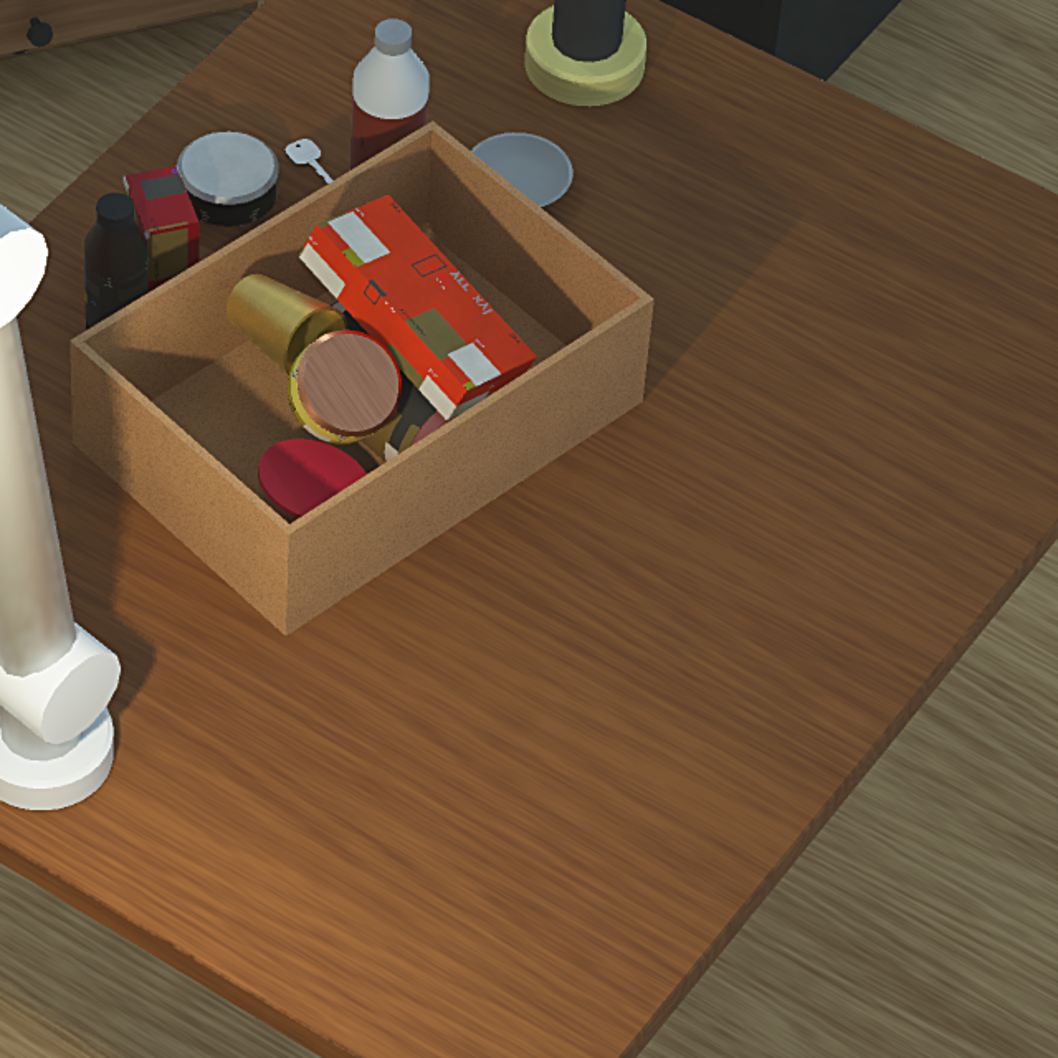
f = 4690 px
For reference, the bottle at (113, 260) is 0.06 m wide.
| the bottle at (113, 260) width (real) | 0.06 m |
